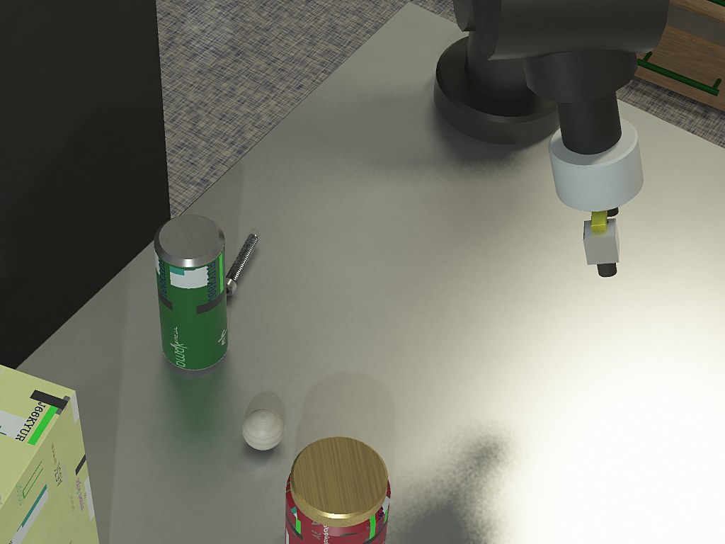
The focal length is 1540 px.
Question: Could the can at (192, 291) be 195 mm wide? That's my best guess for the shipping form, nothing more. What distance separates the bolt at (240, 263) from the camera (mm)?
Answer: about 1300 mm

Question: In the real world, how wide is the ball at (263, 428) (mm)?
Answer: about 31 mm

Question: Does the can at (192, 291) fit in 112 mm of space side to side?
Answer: yep

